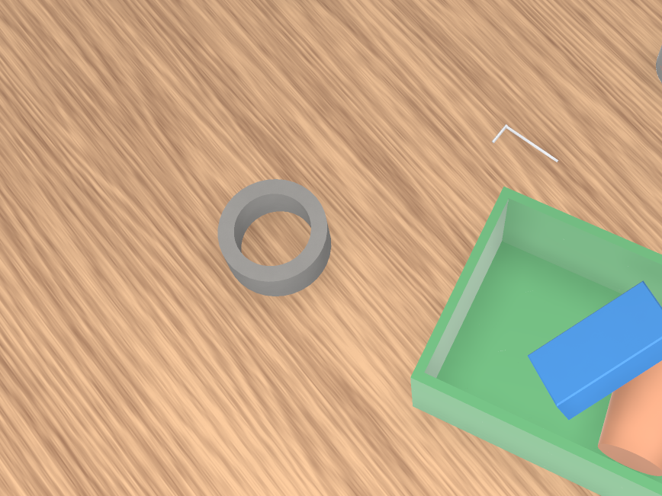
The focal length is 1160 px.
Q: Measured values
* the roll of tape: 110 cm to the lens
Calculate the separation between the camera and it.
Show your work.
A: Depth = 110.0 cm (given)
So the depth is 110.0 cm.
